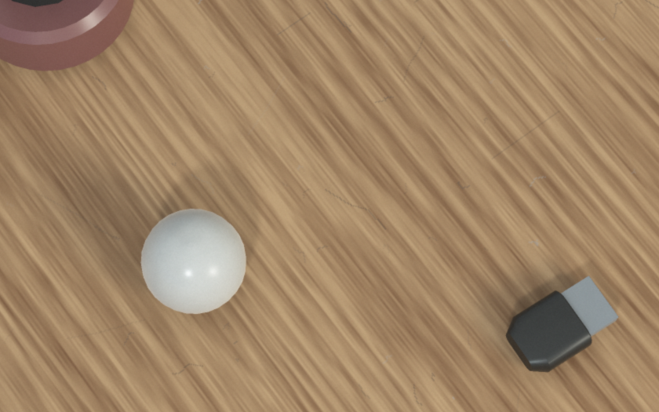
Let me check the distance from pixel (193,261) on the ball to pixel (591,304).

17 centimeters.

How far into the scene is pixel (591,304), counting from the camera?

71 centimeters.

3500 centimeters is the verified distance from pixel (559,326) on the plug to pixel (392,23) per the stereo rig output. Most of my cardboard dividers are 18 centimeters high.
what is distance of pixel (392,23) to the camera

76 centimeters.

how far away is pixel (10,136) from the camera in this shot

74 centimeters.

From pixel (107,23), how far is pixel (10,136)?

6 centimeters.

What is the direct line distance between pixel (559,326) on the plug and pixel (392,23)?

3500 centimeters can't be right. It looks like about 16 centimeters.

